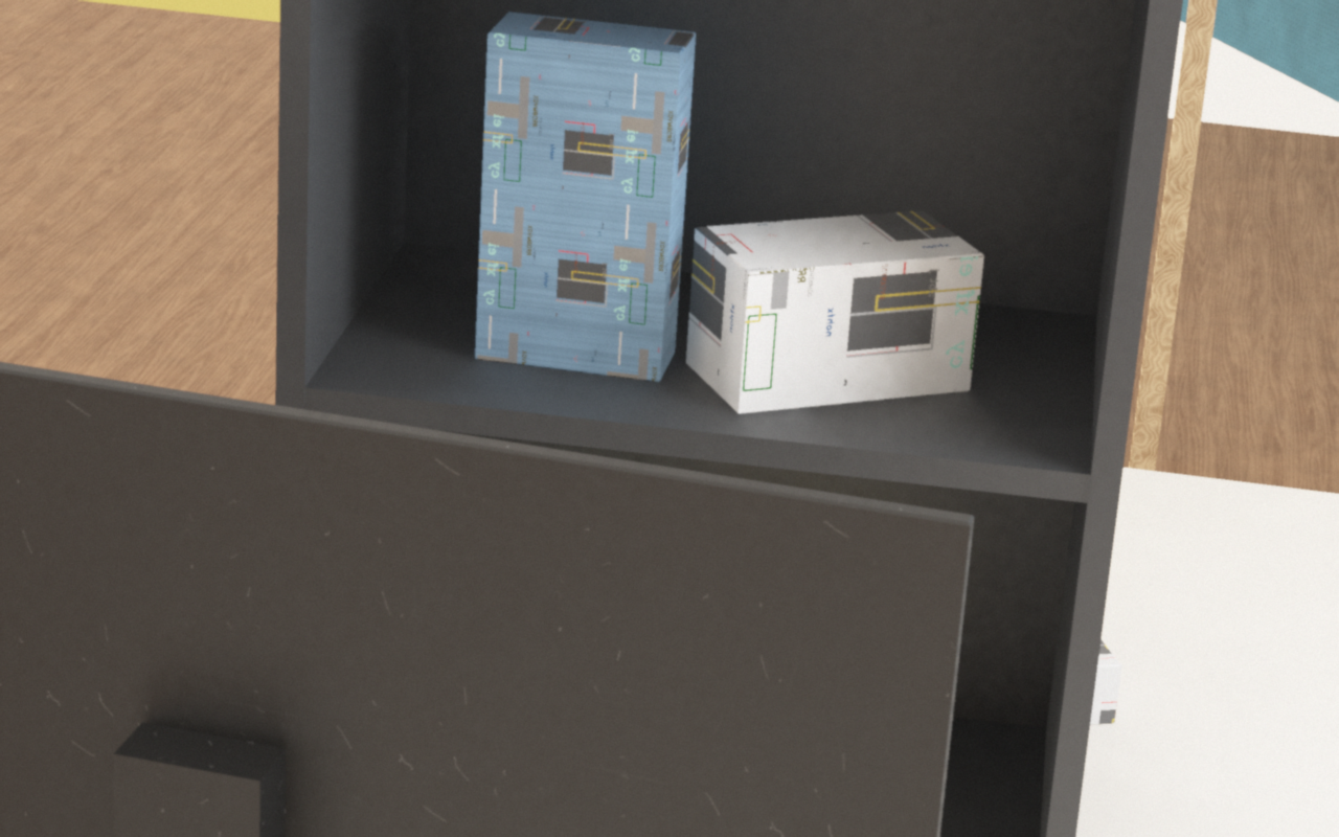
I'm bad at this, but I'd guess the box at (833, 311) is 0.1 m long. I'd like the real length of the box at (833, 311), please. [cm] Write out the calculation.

Distance from the camera ≈ 148.7 cm
Edge pixels: (690, 322), (979, 301)
Span in the image = √((979 - 690)² + (322 - 301)²) = 290 px
Focal length ≈ 3070 px
Real span = distance from the camera · span in the image / focal length = 148.7 · 290 / 3070 = 14.0 cm
